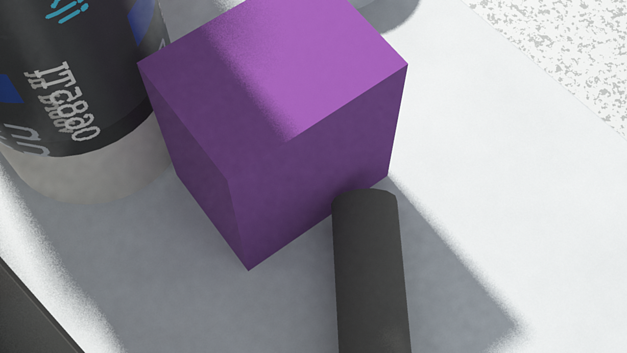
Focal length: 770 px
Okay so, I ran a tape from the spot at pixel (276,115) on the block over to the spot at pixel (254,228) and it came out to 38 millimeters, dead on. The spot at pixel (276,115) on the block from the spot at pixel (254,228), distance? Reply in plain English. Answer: No need to estimate: it's 38 millimeters.
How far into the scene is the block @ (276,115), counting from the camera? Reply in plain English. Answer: 181 millimeters.
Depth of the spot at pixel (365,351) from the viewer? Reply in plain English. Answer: That's 197 millimeters.
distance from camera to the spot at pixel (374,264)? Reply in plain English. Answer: 207 millimeters.
